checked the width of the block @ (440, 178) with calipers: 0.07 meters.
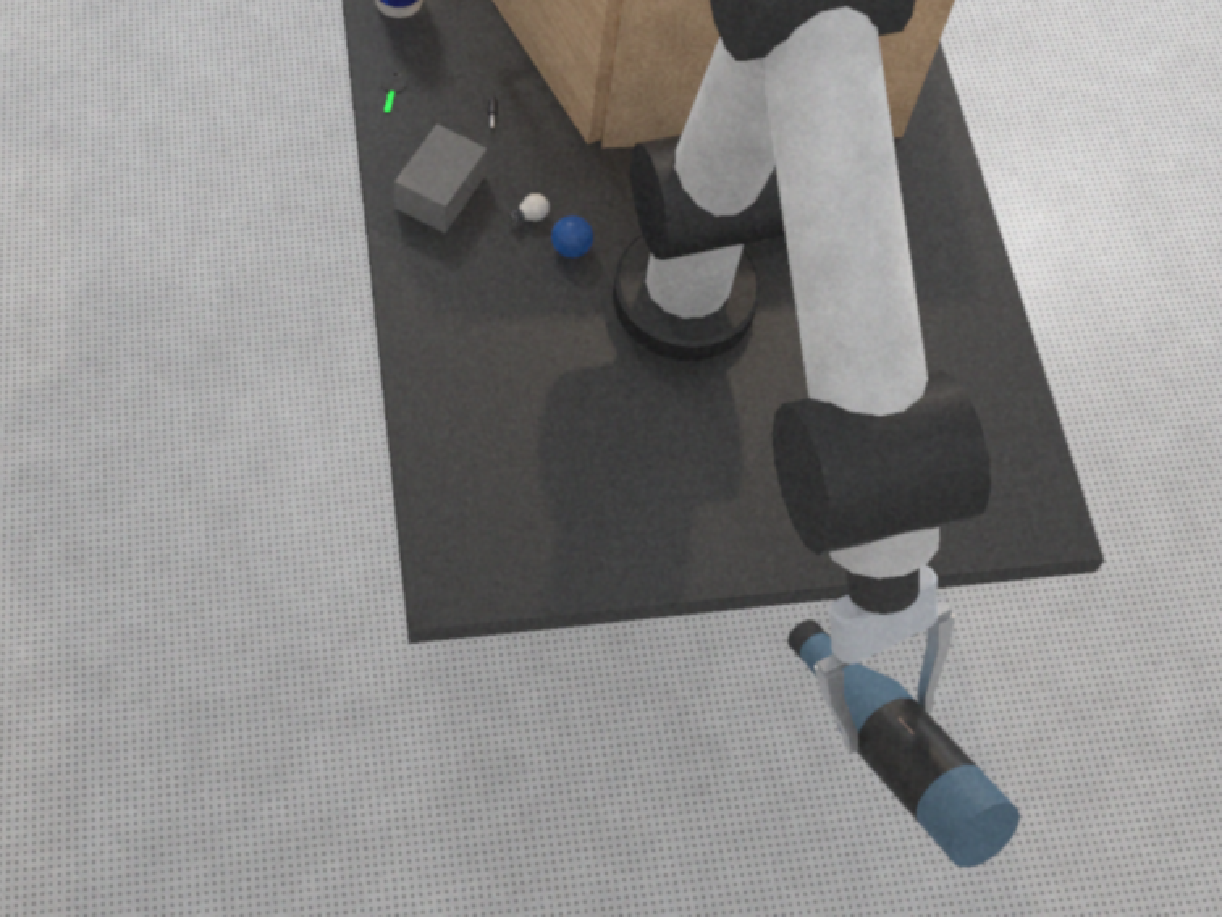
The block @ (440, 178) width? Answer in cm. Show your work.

Physical span ≈ 7.0 cm (as stated)
There's nothing to calculate: the width is 7.0 cm.
